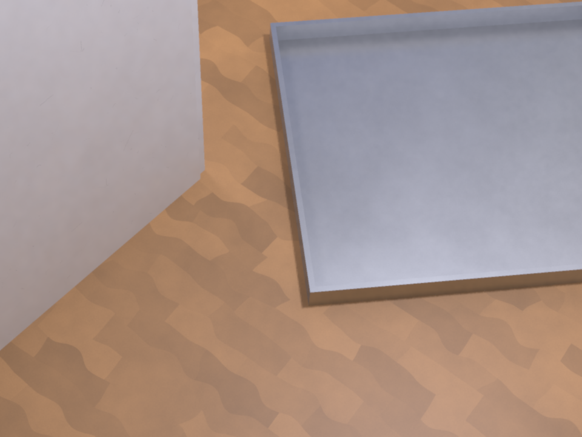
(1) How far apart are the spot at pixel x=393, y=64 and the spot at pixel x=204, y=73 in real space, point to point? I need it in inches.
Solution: Approximately 6.6 inches
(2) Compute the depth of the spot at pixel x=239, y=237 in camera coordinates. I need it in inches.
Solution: Approximately 33.4 inches
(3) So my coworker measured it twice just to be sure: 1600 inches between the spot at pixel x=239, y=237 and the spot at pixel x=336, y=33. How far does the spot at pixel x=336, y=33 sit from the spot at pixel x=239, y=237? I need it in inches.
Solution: Roughly 8.9 inches. The 1600 inches figure must have the wrong number or unit.
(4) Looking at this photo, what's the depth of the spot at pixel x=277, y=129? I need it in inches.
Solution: Approximately 35.7 inches
